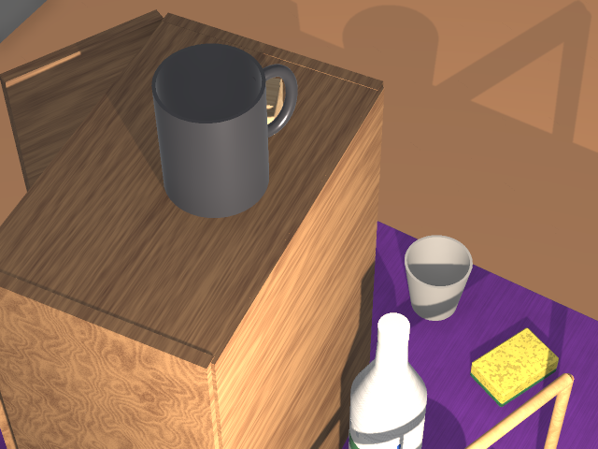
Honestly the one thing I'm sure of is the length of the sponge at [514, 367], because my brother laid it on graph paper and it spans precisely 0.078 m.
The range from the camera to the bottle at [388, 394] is 1.173 m.
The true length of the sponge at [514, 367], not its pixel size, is 0.078 m.
